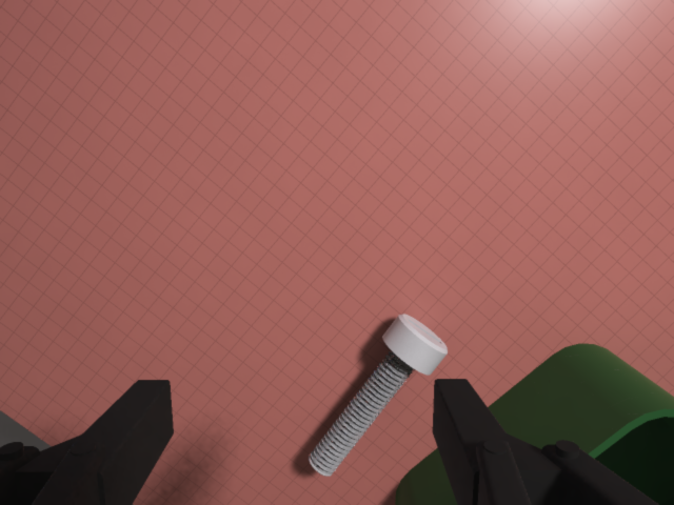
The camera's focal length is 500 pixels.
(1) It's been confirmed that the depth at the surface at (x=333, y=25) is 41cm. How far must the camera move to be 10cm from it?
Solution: 31cm
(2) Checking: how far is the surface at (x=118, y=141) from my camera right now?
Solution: 42.7cm
